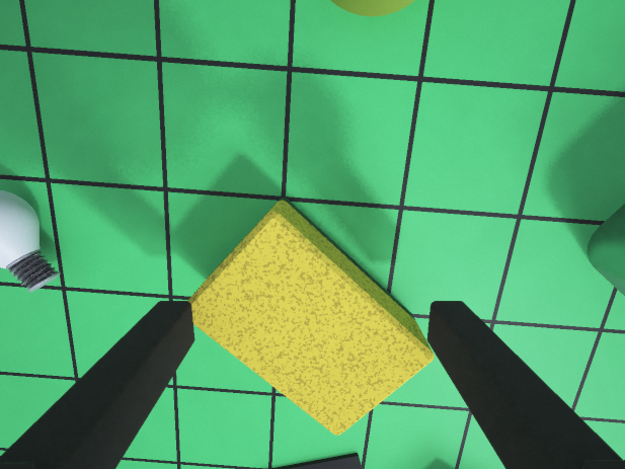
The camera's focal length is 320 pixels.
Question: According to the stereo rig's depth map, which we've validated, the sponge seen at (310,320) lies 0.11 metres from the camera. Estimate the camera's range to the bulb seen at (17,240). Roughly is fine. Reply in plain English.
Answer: It's 0.12 metres away.

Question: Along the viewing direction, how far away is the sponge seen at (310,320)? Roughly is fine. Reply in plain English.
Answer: Depth: 0.11 metres.

